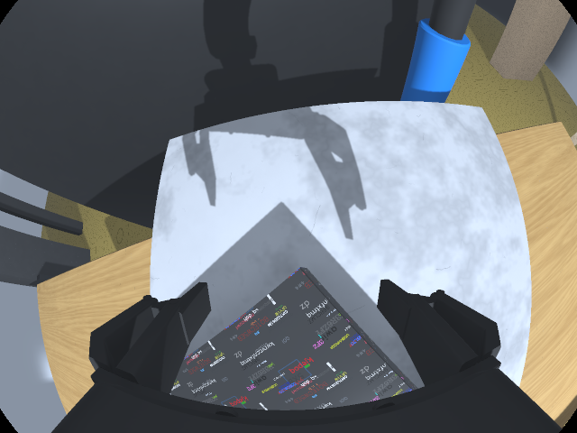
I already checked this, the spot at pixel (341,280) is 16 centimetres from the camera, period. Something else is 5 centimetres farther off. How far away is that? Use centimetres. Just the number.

21

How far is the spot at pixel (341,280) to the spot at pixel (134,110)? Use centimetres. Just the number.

50.8

